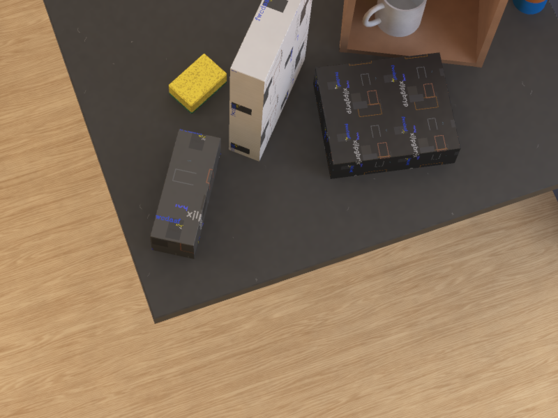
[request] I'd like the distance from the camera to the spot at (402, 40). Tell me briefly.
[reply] The scene depth at the spot at (402, 40) is 238 centimetres.
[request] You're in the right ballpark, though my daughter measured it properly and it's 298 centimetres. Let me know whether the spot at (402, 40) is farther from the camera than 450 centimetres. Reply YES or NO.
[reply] NO
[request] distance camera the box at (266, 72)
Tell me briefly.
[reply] The scene depth at the box at (266, 72) is 253 centimetres.
